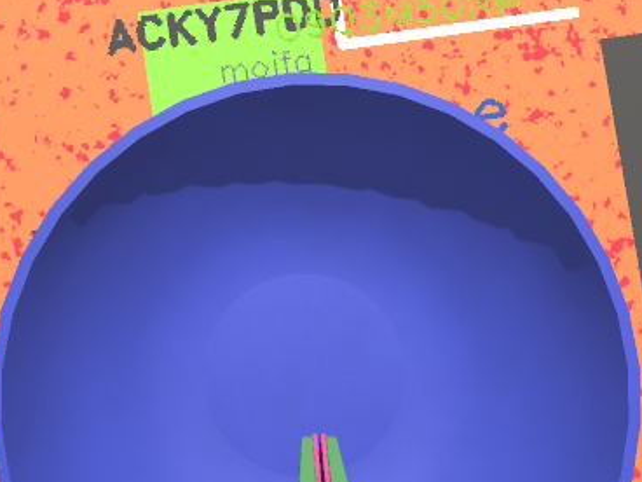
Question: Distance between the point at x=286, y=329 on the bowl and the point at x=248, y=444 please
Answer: 3.7 centimetres

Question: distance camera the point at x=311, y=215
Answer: 19.1 centimetres

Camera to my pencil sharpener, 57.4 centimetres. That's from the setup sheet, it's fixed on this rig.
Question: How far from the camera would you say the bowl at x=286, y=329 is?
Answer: 19.2 centimetres

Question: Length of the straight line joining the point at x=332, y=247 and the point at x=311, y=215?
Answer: 1.2 centimetres

